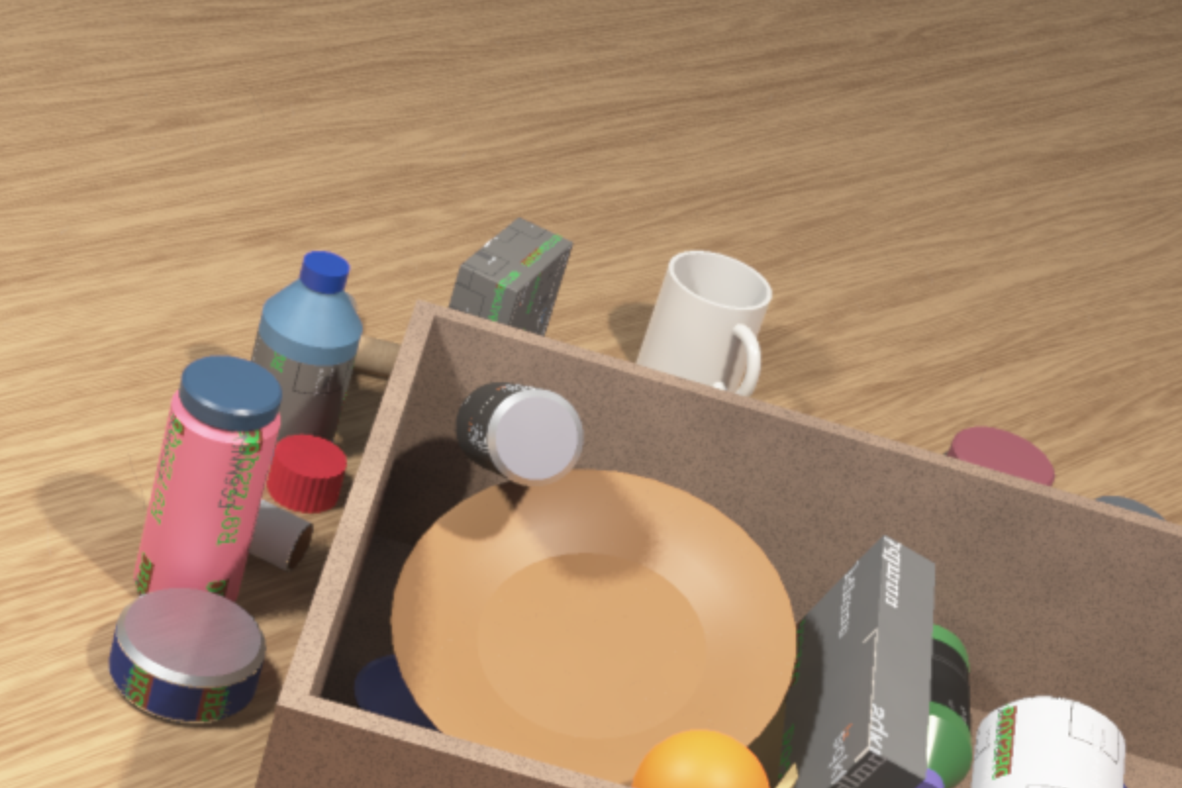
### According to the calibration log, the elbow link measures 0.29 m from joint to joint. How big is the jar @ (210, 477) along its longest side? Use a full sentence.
Along its longest axis, the jar @ (210, 477) measures 0.14 m.

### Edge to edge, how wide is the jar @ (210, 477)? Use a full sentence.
The span of the jar @ (210, 477) from edge to edge is 0.06 m.

